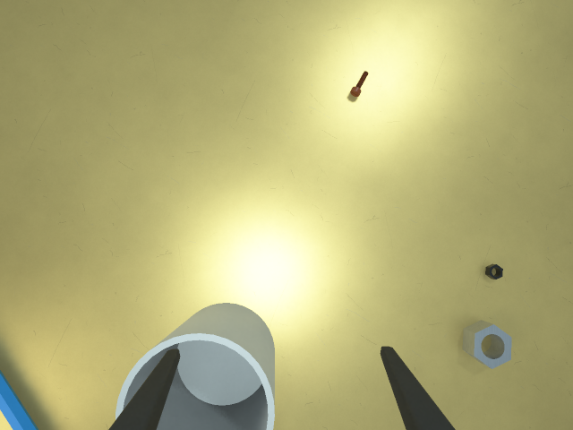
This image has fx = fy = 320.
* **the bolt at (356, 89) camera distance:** 238 millimetres
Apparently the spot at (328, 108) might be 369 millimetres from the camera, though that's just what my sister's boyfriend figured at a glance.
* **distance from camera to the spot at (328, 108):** 243 millimetres
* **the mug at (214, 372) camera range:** 217 millimetres
